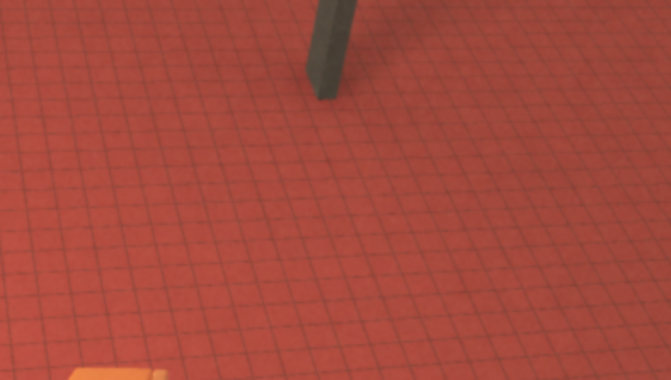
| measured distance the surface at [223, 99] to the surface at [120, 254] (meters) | 0.4 |
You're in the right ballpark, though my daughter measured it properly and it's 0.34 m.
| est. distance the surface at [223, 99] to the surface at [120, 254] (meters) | 0.34 |
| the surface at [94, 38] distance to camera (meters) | 1.89 |
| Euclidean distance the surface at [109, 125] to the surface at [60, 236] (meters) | 0.22 |
